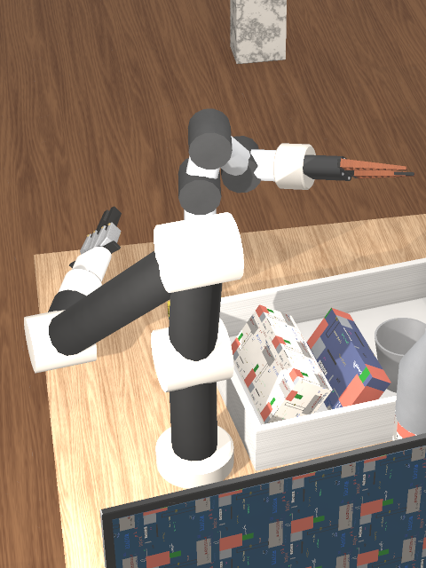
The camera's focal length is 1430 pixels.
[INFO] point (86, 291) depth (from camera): 2.12 m
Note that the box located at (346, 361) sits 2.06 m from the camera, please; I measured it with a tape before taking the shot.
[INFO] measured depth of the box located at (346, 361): 2.06 m
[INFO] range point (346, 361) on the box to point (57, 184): 2.13 m
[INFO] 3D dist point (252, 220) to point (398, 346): 1.78 m
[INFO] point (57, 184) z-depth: 4.06 m
